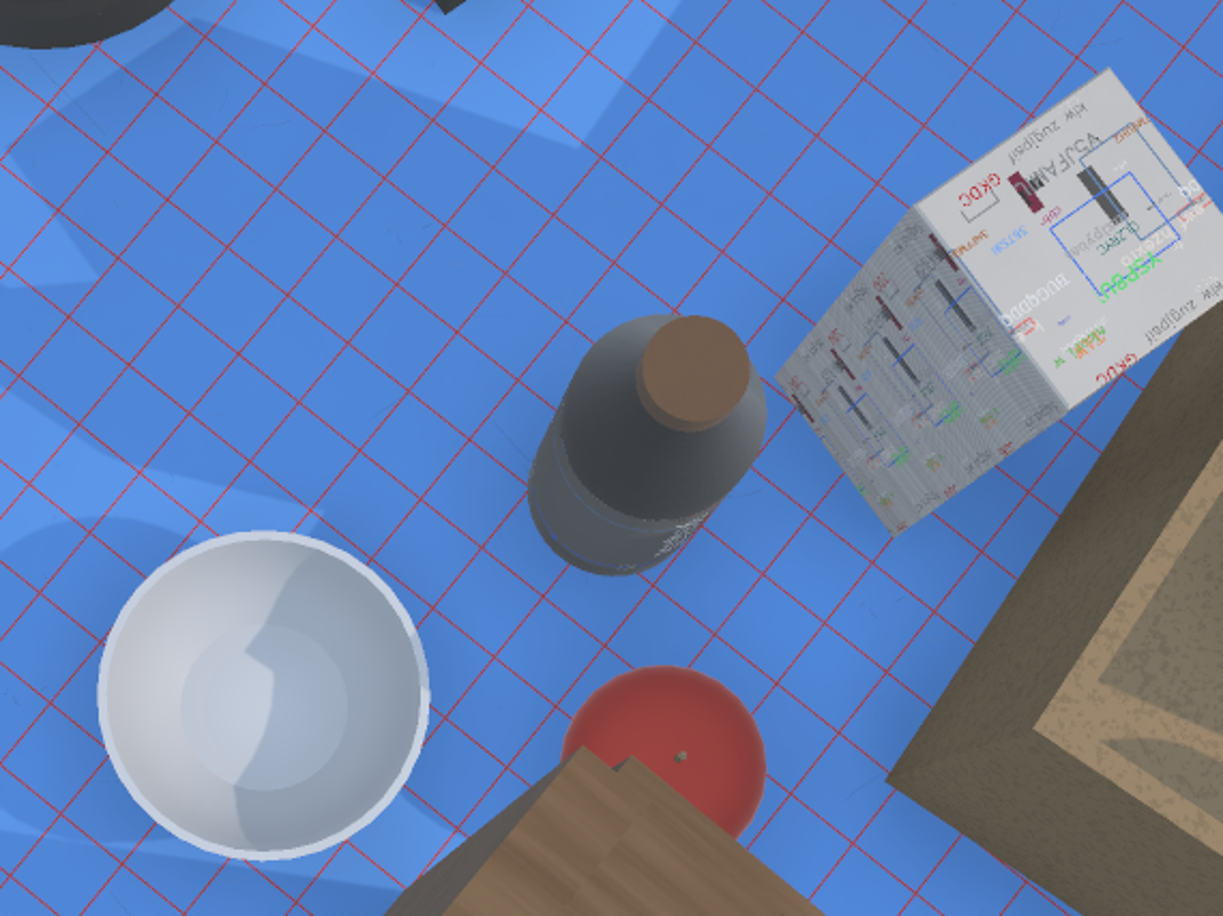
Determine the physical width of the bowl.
11 centimetres or so.
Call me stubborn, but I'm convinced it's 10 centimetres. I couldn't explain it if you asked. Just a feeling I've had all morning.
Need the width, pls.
I'd estimate 11 centimetres.
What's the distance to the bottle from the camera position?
It's 73 centimetres away.
